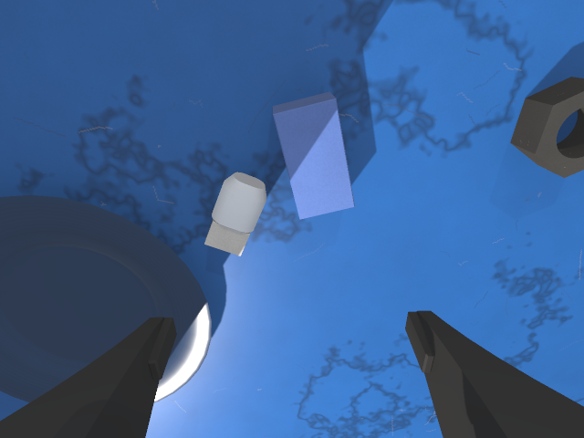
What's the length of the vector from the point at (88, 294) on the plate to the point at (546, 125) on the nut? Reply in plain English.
Close to 256mm.
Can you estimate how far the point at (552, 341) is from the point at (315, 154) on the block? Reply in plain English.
Approximately 228mm.
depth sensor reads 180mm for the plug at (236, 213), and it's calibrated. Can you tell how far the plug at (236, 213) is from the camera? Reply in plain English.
It's 180mm, as stated.
